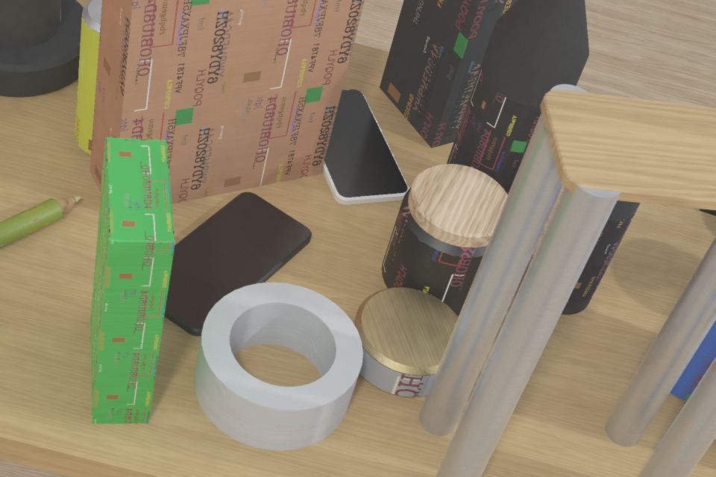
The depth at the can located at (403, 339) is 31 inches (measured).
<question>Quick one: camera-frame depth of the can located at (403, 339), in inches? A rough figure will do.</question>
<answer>I'll go with the given 31 inches.</answer>
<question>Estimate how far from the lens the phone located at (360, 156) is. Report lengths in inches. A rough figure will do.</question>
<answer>That's 37 inches.</answer>
